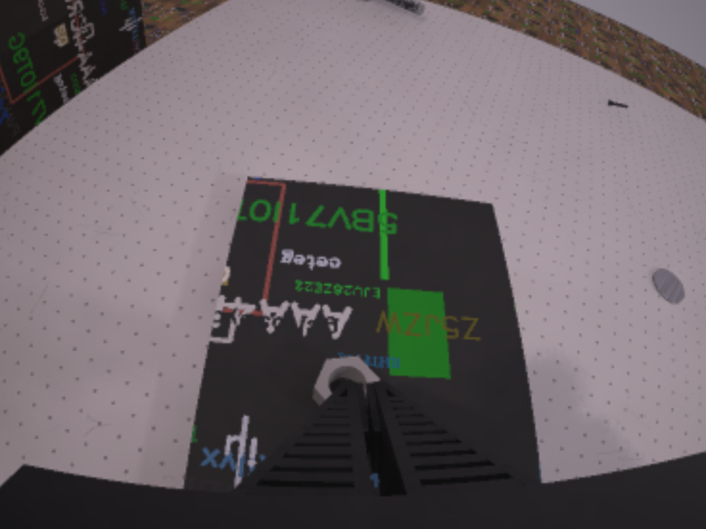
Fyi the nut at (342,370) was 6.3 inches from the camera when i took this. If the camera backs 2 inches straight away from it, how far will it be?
8.3 inches
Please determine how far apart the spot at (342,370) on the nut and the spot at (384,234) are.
2.9 inches
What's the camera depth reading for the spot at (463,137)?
11.1 inches
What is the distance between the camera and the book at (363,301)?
7.3 inches
